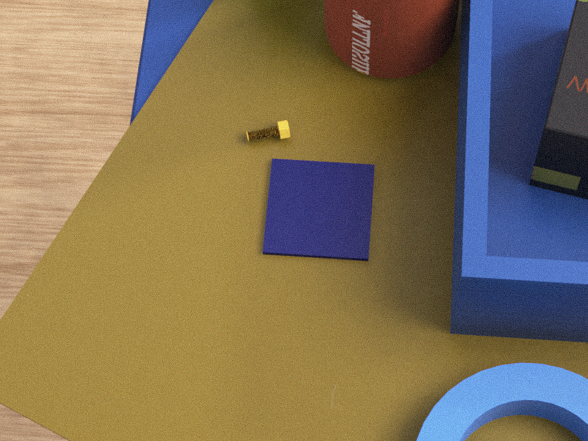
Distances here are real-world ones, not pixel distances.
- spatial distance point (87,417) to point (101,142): 79cm
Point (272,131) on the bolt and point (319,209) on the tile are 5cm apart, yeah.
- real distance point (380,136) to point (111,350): 18cm
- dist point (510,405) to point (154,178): 22cm
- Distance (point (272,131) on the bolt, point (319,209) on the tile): 5cm
